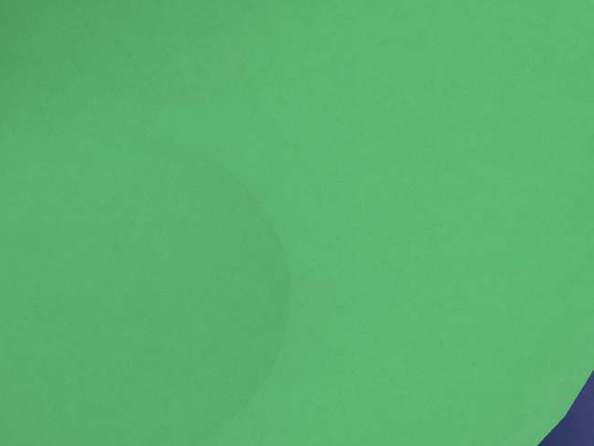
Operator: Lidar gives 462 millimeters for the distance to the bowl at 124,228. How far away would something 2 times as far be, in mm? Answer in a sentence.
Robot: Going by the figure you gave, it's 924 millimeters.
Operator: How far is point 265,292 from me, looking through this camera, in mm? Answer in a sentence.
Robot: The range from the camera to point 265,292 is 454 millimeters.
